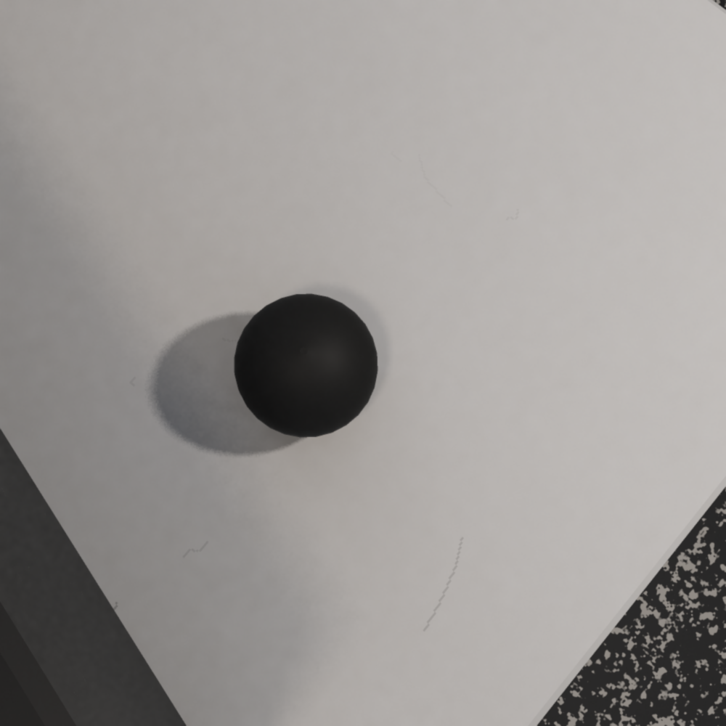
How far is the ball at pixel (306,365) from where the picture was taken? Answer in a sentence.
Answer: The z-distance from the camera to the ball at pixel (306,365) is 44.3 cm.
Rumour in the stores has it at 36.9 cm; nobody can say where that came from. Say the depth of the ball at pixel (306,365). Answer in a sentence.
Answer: In camera coordinates, the ball at pixel (306,365) has a depth of 44.3 cm.
